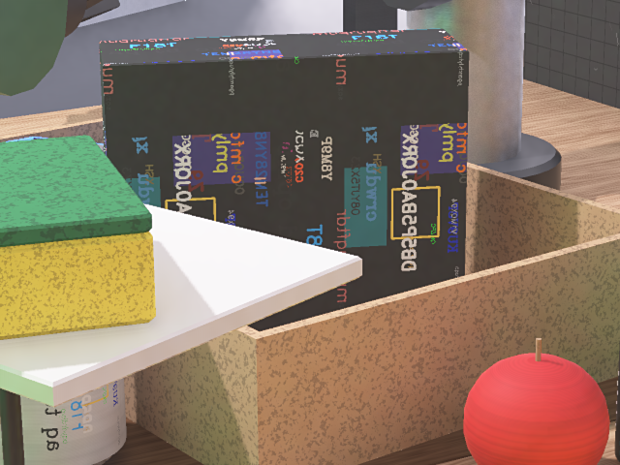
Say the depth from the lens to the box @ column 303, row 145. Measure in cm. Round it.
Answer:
approx. 91 cm
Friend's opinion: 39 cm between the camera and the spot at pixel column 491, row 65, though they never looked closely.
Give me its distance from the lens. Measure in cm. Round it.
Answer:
approx. 115 cm
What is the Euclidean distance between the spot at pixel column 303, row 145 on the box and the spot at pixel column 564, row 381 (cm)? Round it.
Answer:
approx. 22 cm
